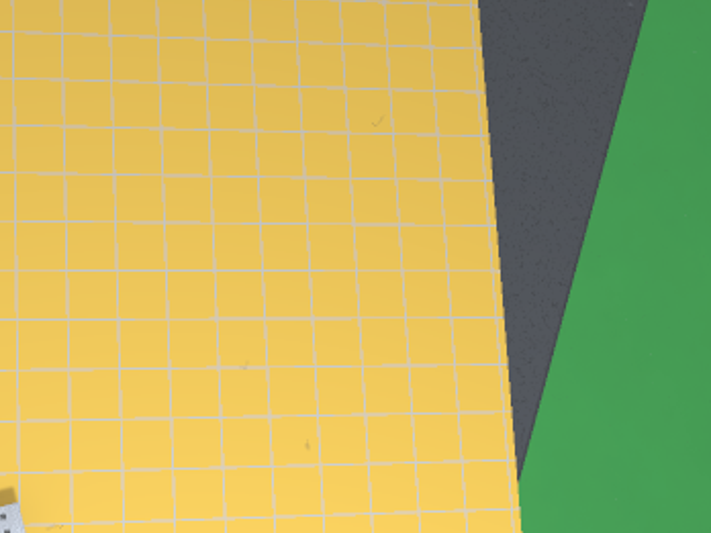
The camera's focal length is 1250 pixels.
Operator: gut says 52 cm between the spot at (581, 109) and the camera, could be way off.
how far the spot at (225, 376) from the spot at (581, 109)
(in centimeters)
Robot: 17.5 centimetres
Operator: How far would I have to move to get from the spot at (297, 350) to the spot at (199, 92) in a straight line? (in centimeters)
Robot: 9.9 centimetres
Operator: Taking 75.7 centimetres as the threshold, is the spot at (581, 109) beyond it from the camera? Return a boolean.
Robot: false
